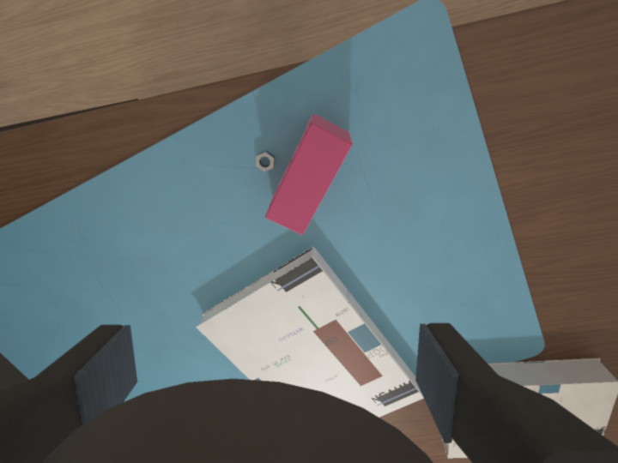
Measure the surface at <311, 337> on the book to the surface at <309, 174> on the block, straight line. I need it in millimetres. 196
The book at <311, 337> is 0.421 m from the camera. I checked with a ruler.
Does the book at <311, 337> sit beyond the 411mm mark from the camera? Yes.
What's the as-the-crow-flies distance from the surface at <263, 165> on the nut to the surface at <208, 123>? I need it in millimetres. 65
